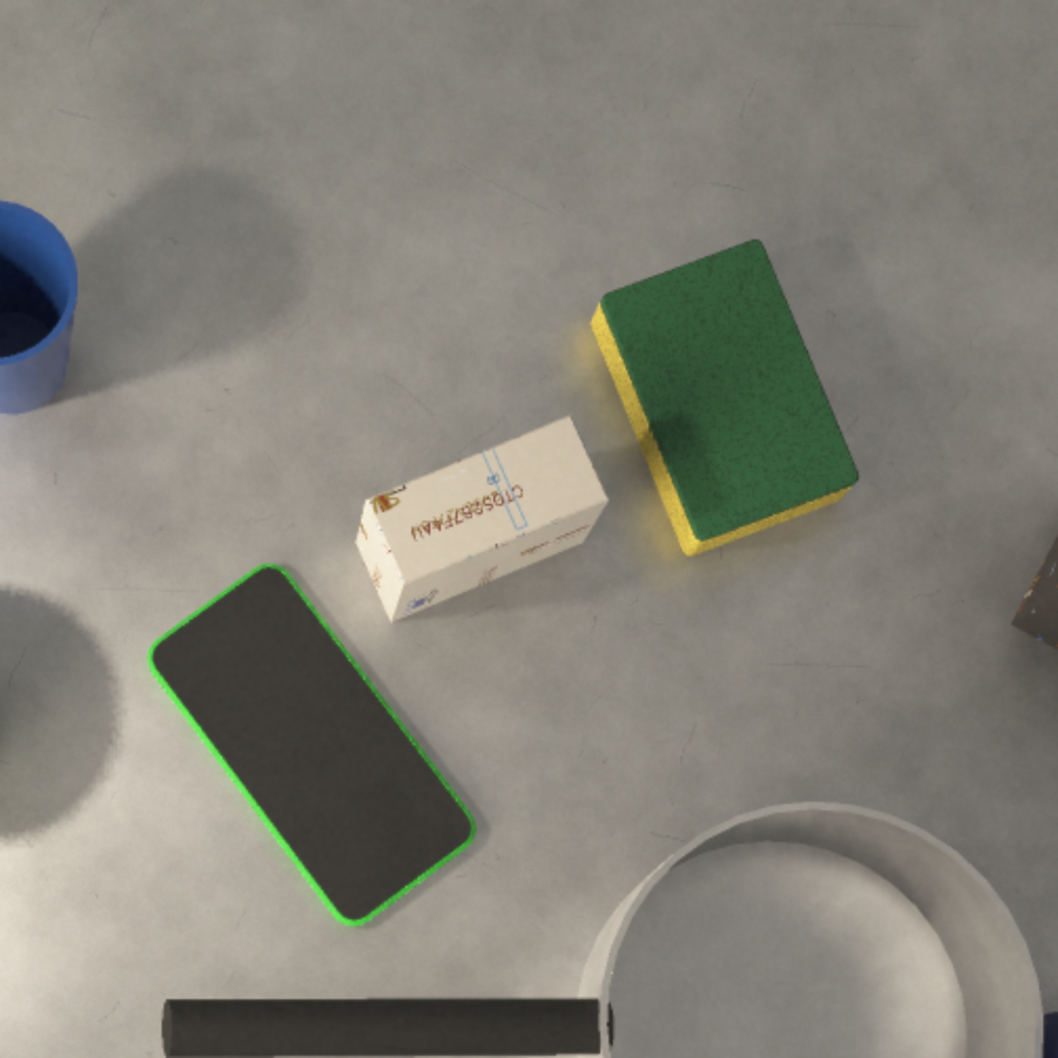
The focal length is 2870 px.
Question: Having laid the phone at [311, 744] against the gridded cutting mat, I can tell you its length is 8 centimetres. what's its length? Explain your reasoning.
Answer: True size: about 8.0 cm (from the question)
There's nothing to calculate: the length is 8.0 cm.
